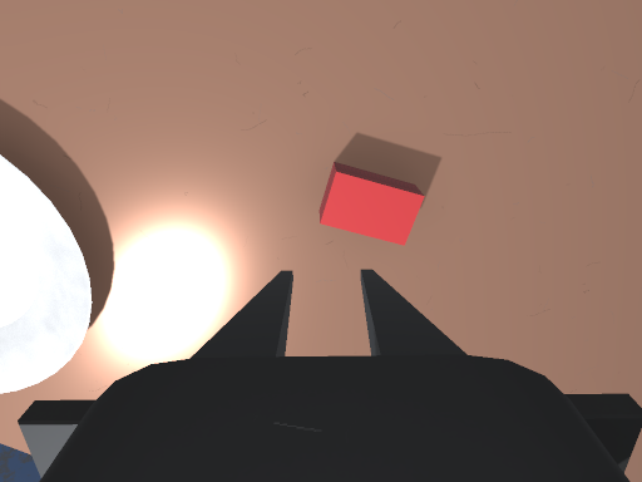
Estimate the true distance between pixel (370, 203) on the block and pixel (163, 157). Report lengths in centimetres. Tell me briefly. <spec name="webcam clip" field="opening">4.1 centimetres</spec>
Looks like 14.1cm.
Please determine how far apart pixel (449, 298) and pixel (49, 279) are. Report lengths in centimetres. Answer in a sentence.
They're about 30.3cm apart.
